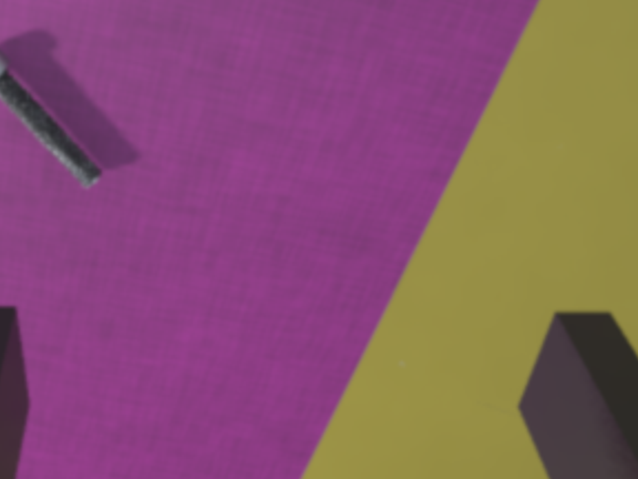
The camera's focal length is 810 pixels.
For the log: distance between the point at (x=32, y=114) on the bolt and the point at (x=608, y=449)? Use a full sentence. The direct distance between the point at (x=32, y=114) on the bolt and the point at (x=608, y=449) works out to 0.176 metres.
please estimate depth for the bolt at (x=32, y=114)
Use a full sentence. The camera is separated from the bolt at (x=32, y=114) by 0.226 metres.
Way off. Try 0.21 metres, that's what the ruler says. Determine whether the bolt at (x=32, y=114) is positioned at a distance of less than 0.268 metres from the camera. yep
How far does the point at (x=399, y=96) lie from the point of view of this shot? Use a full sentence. The depth of the point at (x=399, y=96) is 0.23 metres.
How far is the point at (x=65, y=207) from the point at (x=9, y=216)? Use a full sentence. In the real scene, the point at (x=65, y=207) and the point at (x=9, y=216) are separated by 0.018 metres, point to point.
